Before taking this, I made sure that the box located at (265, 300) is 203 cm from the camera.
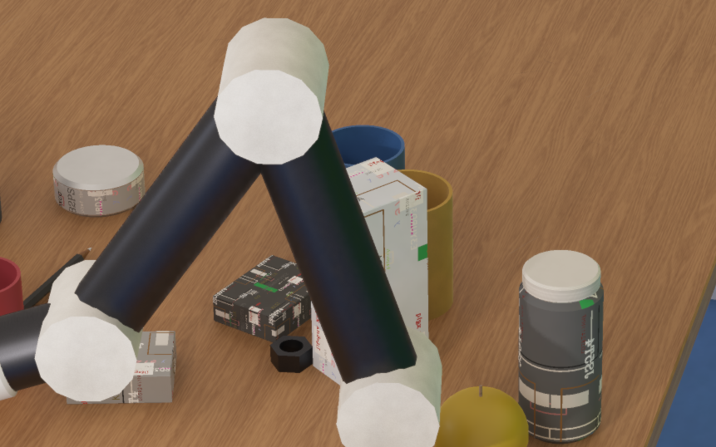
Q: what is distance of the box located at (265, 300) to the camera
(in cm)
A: 203
